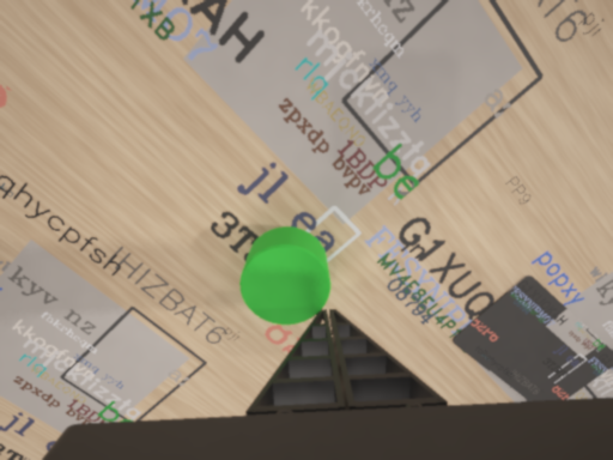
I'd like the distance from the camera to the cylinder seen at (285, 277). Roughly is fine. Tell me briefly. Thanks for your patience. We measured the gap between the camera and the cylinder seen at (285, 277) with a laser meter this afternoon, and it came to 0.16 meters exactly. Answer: From what you told me, 0.16 meters.
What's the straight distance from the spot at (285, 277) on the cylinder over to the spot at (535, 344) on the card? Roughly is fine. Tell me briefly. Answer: 0.16 meters
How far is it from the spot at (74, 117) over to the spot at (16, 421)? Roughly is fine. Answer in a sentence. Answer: I get 0.21 meters.
